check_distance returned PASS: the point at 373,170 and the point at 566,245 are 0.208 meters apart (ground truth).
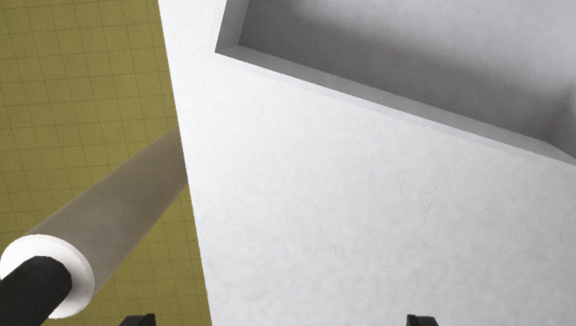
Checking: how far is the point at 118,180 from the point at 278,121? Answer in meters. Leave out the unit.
0.282

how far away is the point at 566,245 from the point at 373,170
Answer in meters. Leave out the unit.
0.208

